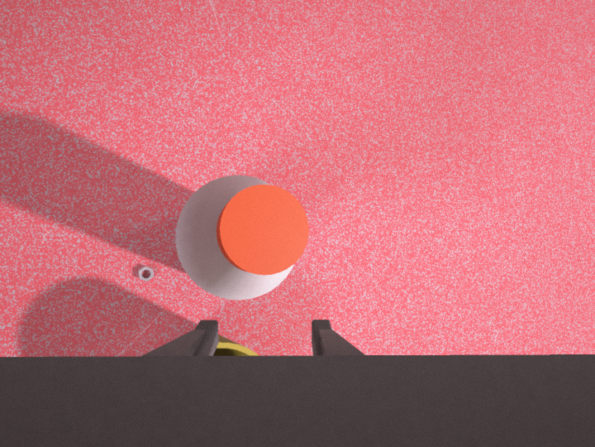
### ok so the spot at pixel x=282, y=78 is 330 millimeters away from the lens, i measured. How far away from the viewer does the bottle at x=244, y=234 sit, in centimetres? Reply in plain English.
The depth is 12.7 cm.

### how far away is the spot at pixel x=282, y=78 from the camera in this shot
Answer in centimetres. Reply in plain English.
Based on your figure, 33 cm.

